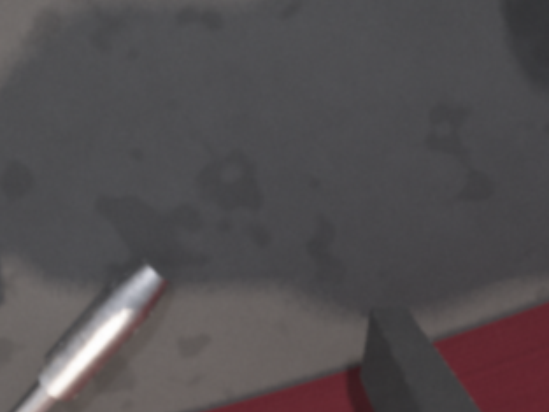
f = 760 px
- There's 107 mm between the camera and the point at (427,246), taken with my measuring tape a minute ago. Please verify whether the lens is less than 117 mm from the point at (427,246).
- yes
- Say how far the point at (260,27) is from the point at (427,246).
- 40 mm
